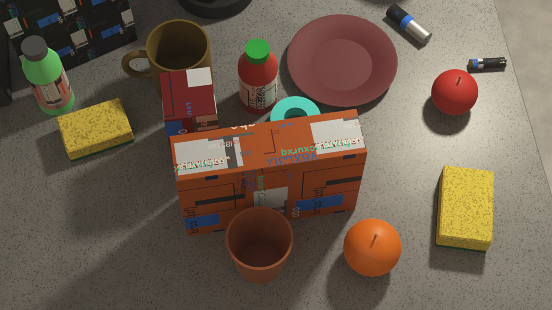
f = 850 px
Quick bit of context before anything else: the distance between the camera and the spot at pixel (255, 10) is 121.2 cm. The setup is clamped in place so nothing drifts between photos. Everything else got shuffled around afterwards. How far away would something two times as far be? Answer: That would be 242.4 cm.
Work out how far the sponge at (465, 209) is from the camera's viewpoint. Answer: The camera is 103.3 cm from the sponge at (465, 209).
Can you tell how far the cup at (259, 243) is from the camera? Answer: 104.4 cm.
